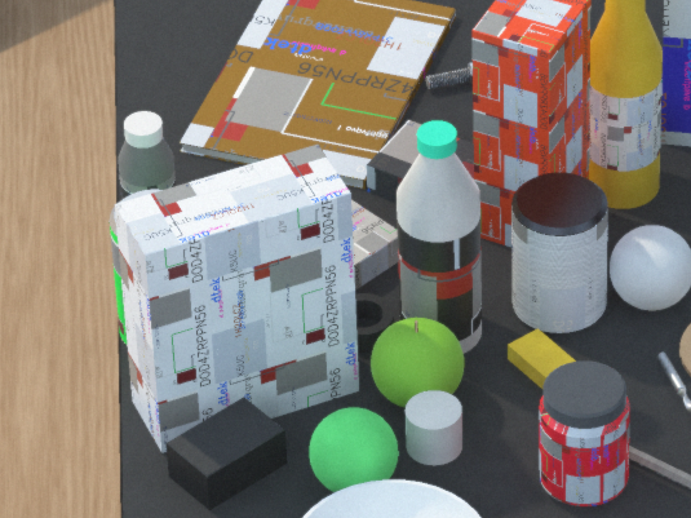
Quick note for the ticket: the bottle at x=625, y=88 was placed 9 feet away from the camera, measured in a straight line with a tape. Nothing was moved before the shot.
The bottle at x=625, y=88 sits 9 feet from the camera.
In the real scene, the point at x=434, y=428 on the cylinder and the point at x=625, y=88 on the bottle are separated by 0.9 feet, point to point.
